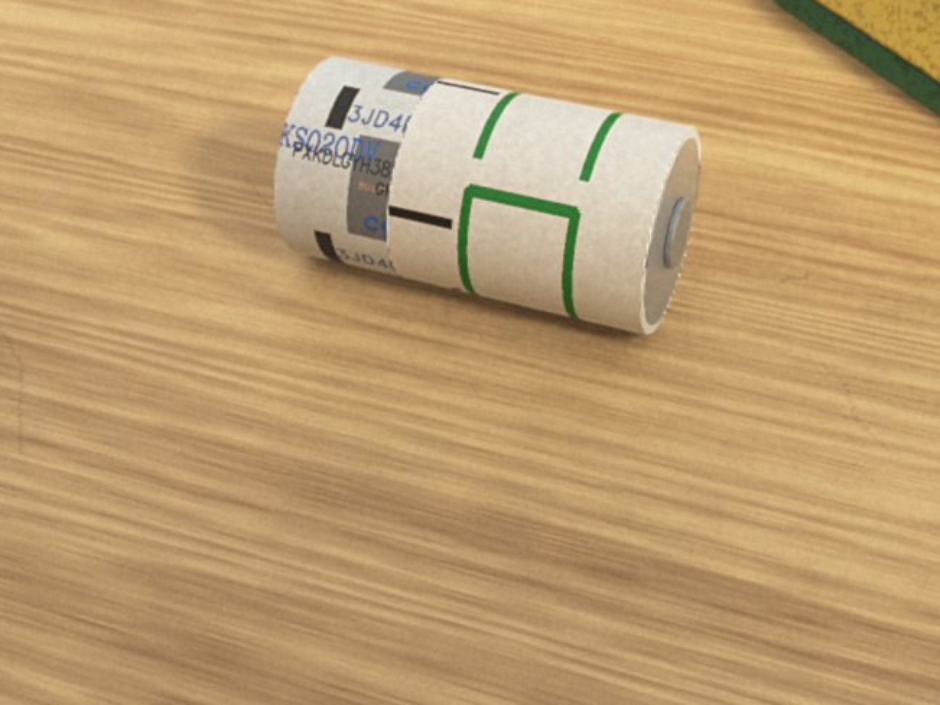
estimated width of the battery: 3 centimeters
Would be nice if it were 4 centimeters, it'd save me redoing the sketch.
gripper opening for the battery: 3 centimeters
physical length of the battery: 7 centimeters
